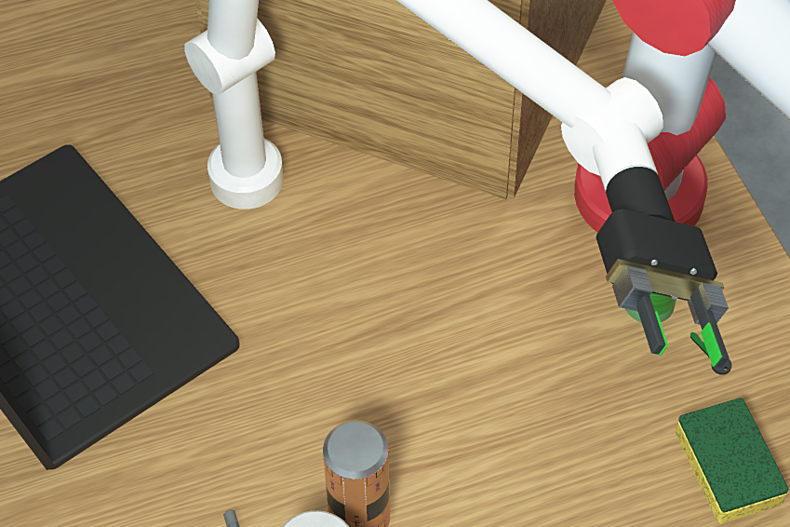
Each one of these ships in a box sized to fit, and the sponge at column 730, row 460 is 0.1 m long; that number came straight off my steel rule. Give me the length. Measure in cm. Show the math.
Physical span: about 10.0 cm (your figure)
No estimate is needed, so the answer is 10.0 cm.
